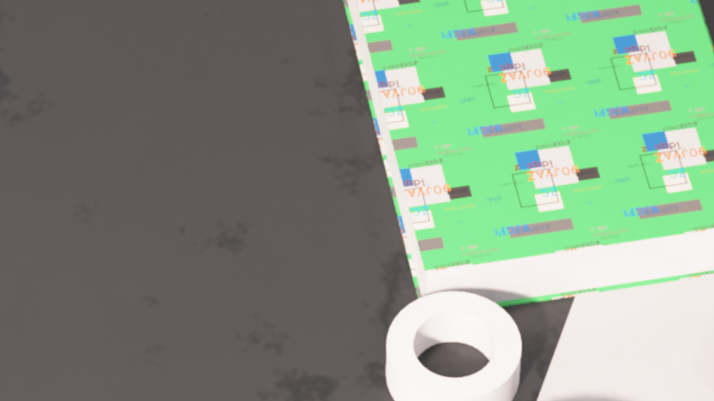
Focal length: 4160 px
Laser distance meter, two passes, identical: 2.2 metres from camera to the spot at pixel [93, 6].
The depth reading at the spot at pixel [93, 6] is 2.2 metres.
